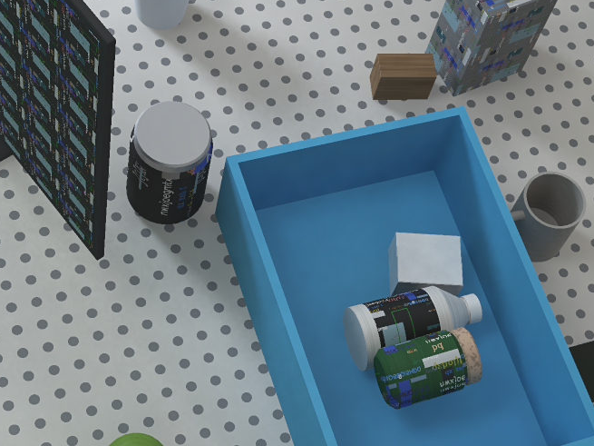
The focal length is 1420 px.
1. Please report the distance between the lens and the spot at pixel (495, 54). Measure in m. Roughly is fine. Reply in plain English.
Around 1.6 m.
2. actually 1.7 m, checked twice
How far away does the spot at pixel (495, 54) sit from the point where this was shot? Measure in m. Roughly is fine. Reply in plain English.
You said it's 1.7 m.
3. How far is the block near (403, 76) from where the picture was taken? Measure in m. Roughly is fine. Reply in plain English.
The camera is 1.7 m from the block near (403, 76).
